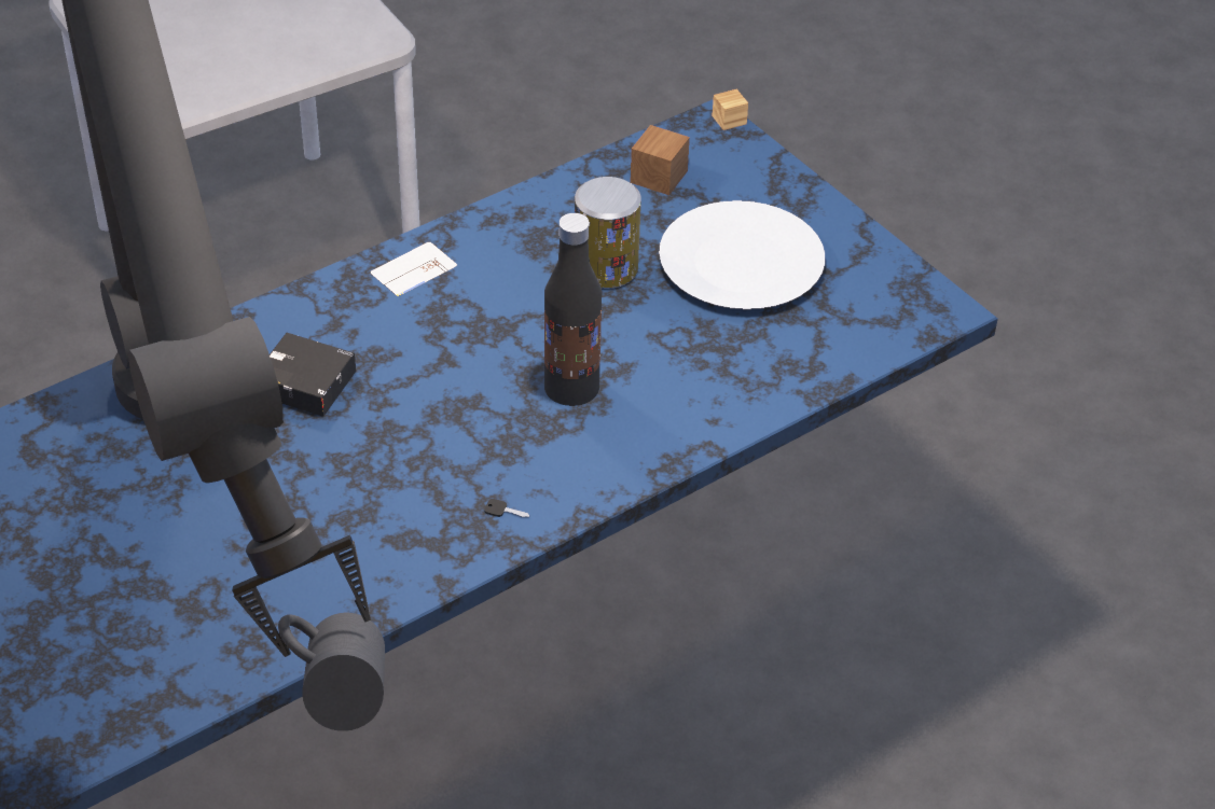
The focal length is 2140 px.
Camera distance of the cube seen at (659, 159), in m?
2.53m.
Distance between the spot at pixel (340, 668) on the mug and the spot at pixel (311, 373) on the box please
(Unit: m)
The distance is about 0.58m.
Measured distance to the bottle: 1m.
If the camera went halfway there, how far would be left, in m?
It works out to 0.5m.
